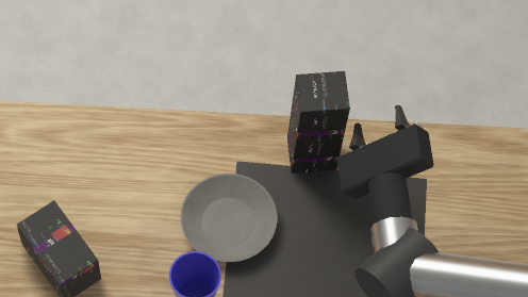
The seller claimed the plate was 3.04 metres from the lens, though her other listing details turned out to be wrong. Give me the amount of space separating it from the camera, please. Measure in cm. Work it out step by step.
Real size: about 15.2 cm
Edge pixels: (181, 217), (276, 217)
Apparent size = 276 - 181 = 95 px
Focal length: about 1390 px
Depth = focal length * real size / apparent size = 1390 * 15.2 / 95 = 222.4 cm
